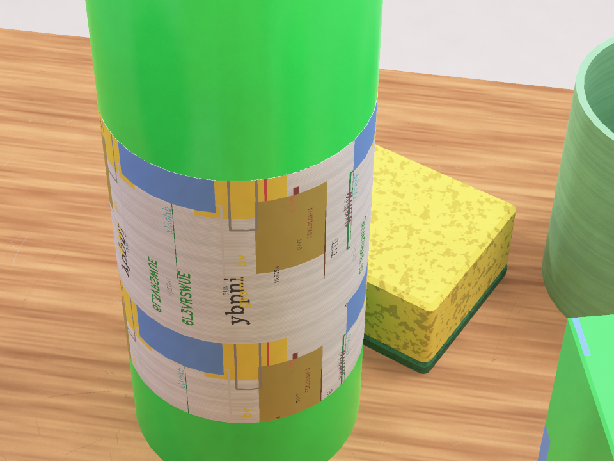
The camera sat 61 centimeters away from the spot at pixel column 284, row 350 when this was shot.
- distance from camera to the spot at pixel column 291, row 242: 56 centimeters
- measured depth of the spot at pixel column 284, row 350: 61 centimeters
